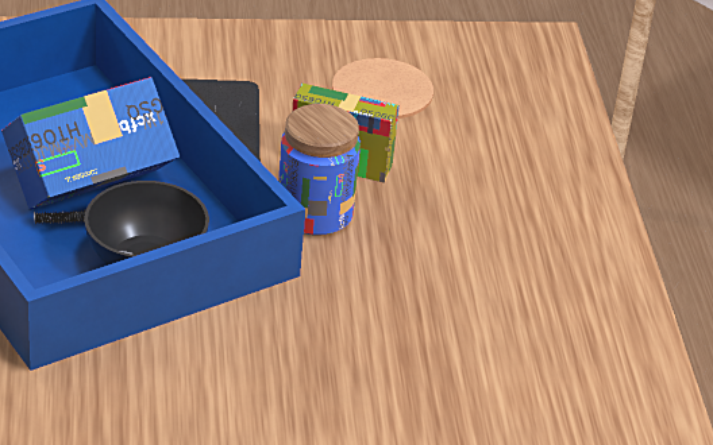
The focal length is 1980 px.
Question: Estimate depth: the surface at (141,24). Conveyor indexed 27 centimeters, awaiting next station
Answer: 203 centimeters

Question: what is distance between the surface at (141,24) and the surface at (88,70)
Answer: 10 centimeters

